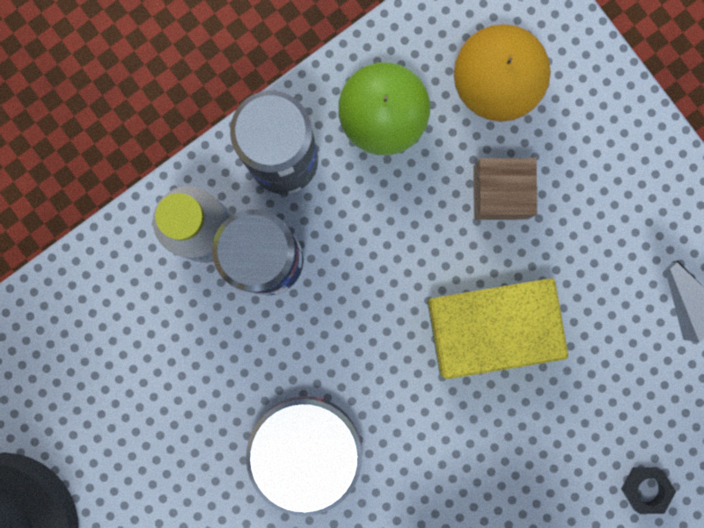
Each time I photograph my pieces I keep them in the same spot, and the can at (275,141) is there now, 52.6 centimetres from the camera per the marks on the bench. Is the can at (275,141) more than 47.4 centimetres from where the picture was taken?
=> yes
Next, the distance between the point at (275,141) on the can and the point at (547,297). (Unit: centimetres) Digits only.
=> 18.6
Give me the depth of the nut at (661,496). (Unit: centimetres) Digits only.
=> 61.4
